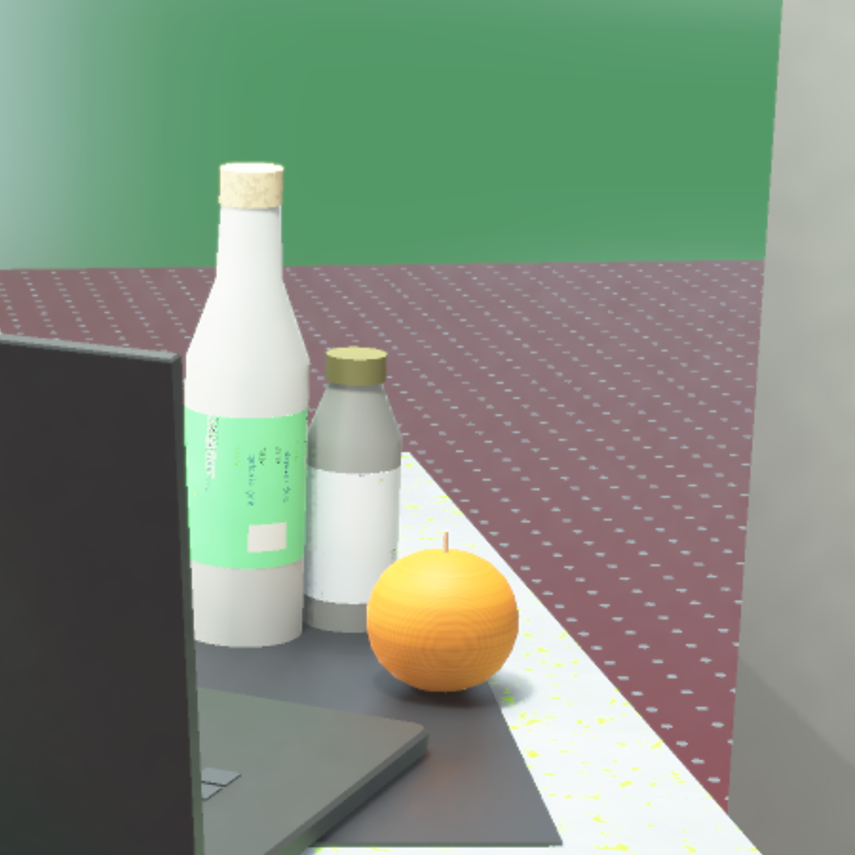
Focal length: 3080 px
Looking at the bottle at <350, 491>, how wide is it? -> 5 cm.
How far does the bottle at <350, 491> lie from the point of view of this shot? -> 151 cm.
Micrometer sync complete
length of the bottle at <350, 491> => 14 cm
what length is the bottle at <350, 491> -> 14 cm.
